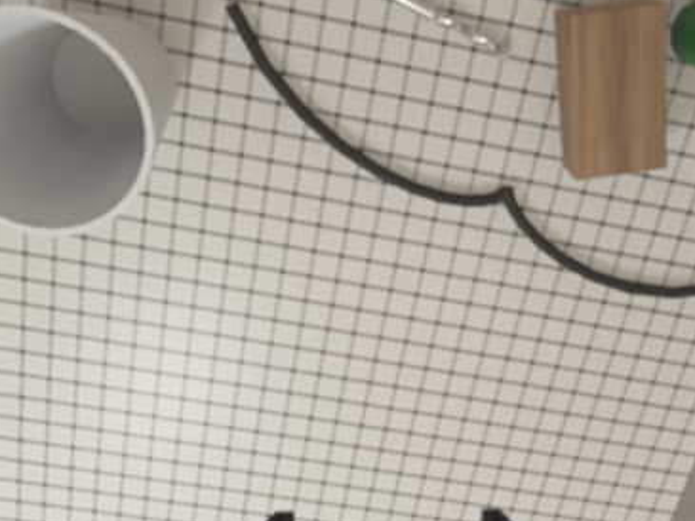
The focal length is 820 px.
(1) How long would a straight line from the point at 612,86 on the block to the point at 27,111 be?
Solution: ~10.4 in
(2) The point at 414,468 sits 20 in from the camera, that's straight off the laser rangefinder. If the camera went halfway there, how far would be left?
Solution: 10 in
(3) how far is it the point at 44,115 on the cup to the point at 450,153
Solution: ~7.9 in
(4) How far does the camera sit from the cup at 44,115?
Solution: ~16.1 in
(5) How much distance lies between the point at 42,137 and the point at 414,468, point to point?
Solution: ~11.2 in
